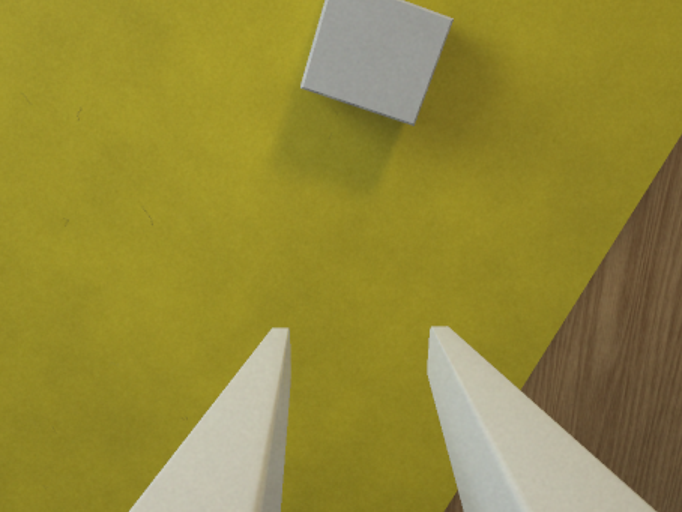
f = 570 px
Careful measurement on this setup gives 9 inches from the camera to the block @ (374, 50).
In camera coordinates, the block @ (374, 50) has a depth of 9 inches.
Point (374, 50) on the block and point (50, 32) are 5 inches apart.
